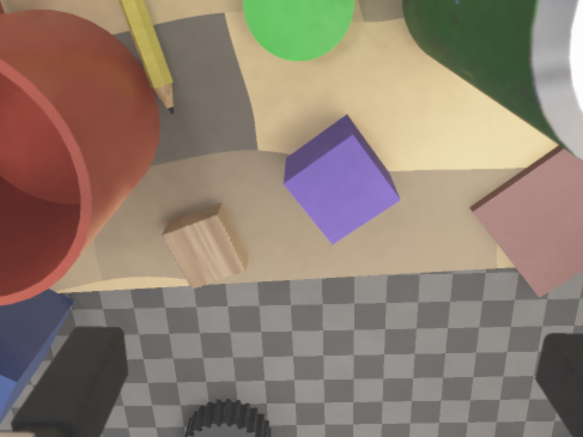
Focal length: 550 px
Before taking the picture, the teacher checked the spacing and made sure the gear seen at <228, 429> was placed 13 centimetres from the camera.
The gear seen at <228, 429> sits 13 centimetres from the camera.
